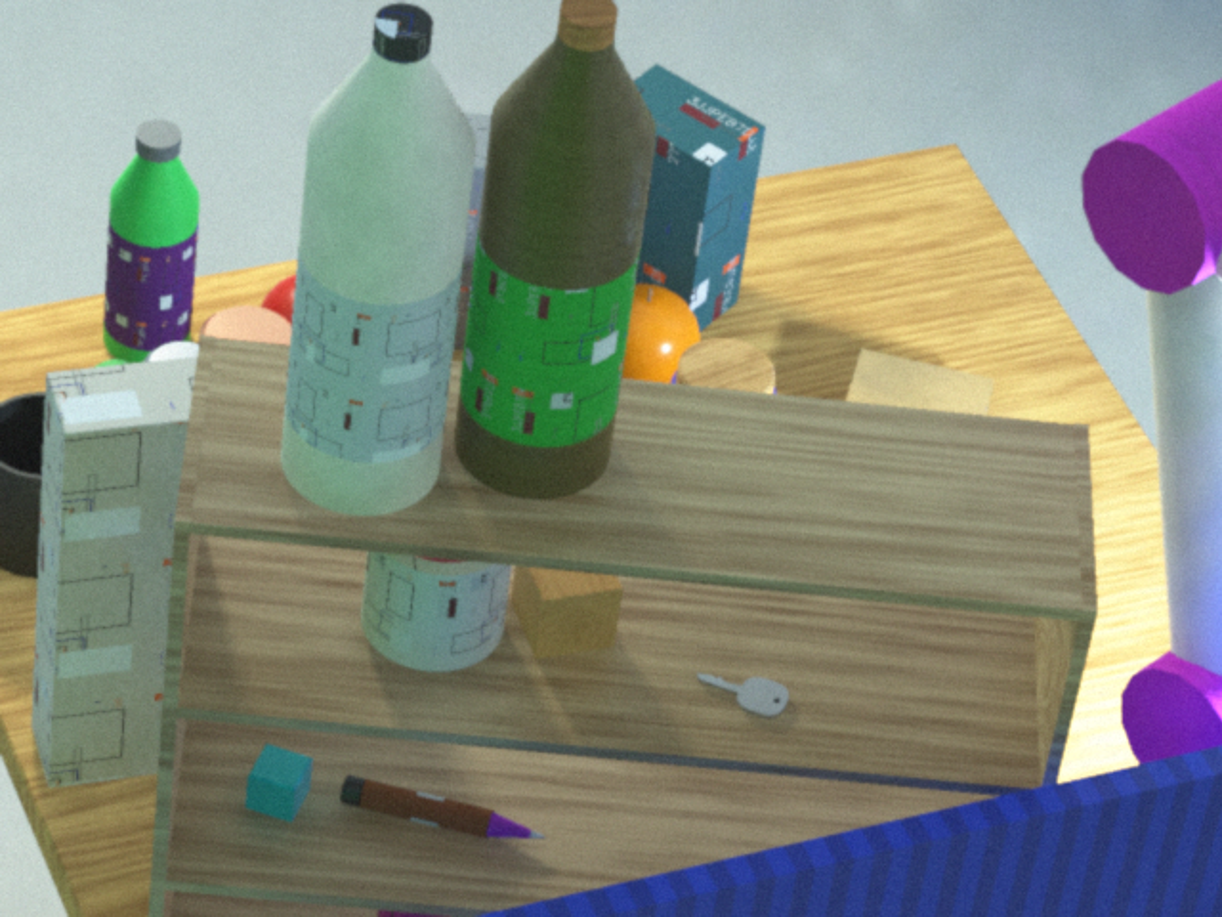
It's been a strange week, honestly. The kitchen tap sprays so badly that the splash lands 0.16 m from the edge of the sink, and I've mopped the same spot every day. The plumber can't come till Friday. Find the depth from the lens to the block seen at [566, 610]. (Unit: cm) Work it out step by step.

True size: about 6.1 cm
Opposite edges: (514, 610), (616, 620)
Size in the image = sqrt((616 - 514)^2 + (620 - 610)^2) = 102 px
Focal length: about 5180 px
Distance = focal length * true size / size in the image = 5180 * 6.1 / 102 = 309.8 cm
